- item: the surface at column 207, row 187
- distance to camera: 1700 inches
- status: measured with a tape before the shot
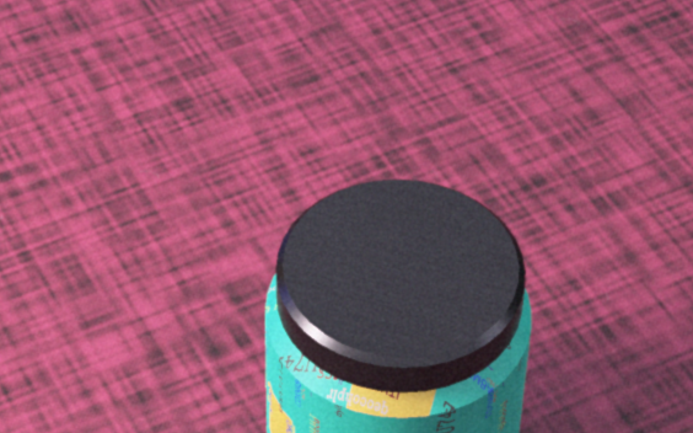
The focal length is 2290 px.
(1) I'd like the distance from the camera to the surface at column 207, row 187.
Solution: Roughly 31.2 inches. The 1700 inches figure must have the wrong number or unit.
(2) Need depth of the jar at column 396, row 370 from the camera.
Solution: 24.4 inches
